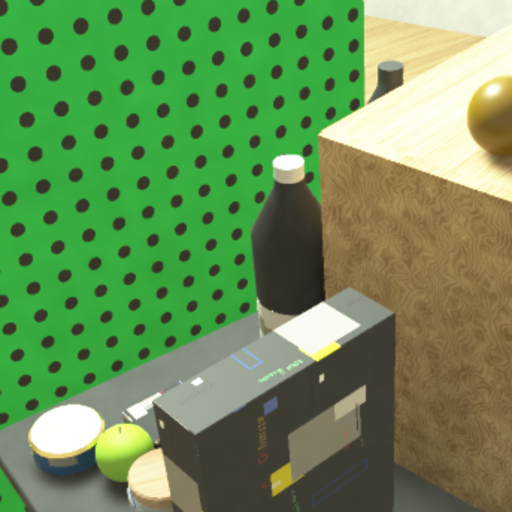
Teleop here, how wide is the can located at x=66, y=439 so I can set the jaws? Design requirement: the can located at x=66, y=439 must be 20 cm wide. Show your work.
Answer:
Depth ≈ 106.1 cm
Edge pixels: (29, 440), (97, 440)
Span in pixels = 97 − 29 = 68 px
Focal length ≈ 970 px
Actual span = depth × span in pixels / focal length = 106.1 × 68 / 970 = 7.4 cm
